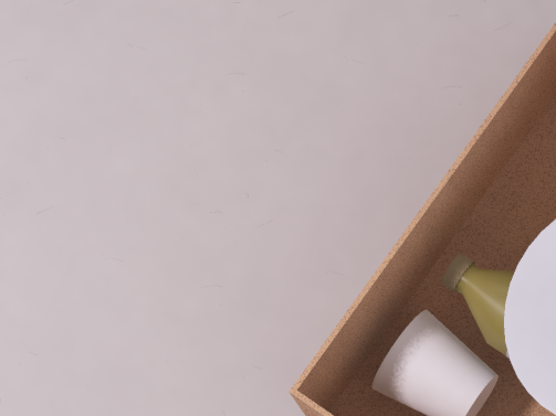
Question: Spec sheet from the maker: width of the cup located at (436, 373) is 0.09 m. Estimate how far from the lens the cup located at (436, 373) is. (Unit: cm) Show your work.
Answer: Physical size = 9.0 cm (given)
Edges: (394, 345), (482, 404)
Size in the image = √((482 − 394)² + (404 − 345)²) = 106 px
Focal length ≈ 2740 px
Distance = focal length × physical size / size in the image = 2740 × 9.0 / 106 = 232.6 cm
